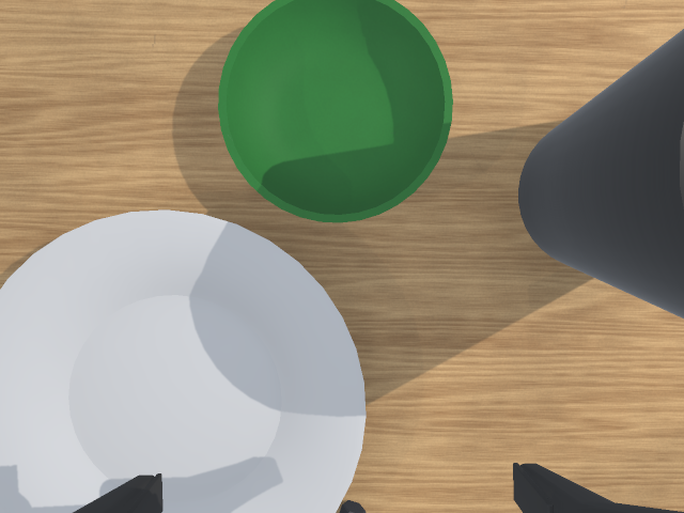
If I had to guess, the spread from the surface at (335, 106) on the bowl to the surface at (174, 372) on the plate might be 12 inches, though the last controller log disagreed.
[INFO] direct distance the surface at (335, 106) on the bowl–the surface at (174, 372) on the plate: 5 inches.
